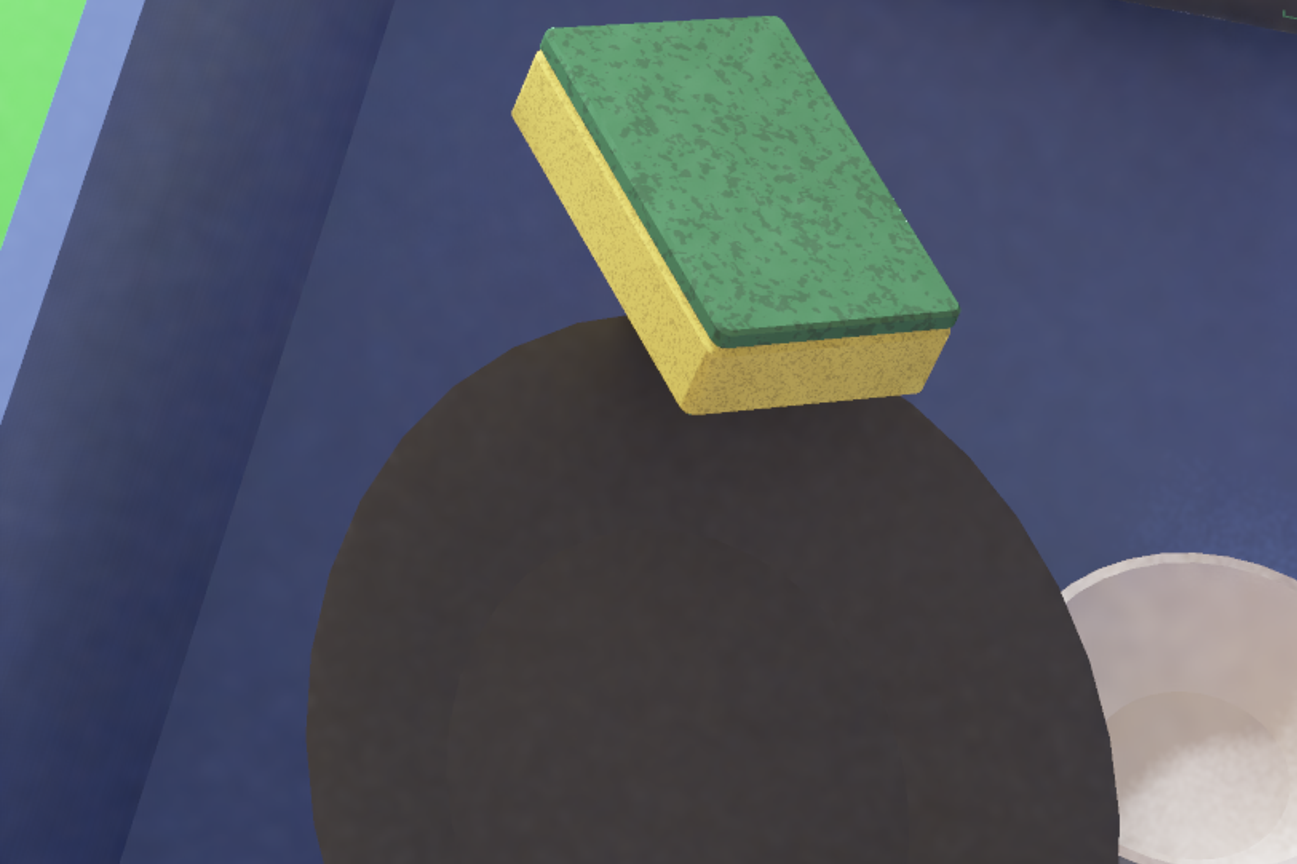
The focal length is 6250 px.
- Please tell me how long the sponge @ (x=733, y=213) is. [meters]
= 0.11
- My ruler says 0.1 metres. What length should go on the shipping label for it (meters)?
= 0.1
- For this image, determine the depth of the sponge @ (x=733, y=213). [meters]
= 1.35
